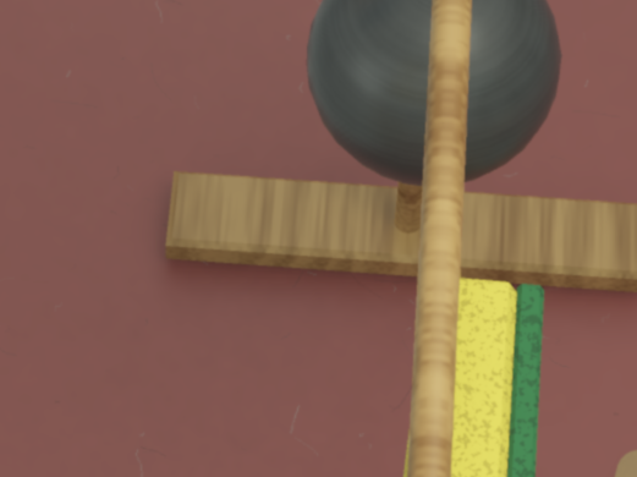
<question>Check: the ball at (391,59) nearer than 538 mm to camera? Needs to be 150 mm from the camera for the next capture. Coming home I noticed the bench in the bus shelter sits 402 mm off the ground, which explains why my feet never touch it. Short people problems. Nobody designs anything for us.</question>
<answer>nope</answer>
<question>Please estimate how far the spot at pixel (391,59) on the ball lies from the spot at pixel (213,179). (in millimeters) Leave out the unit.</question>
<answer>243</answer>
